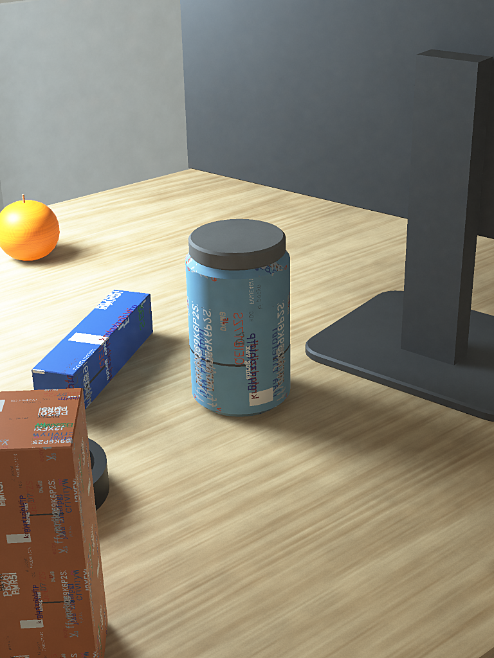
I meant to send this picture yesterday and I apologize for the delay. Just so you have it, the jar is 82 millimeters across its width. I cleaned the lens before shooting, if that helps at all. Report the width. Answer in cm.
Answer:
8.2 cm
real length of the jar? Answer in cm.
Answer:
16.2 cm
